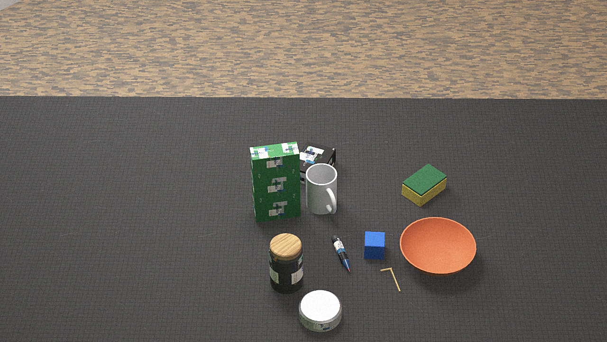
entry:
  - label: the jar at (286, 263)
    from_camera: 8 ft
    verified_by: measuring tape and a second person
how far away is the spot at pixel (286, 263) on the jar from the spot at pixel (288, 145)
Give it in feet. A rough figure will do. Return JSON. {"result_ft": 1}
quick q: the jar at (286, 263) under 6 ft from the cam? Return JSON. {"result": false}
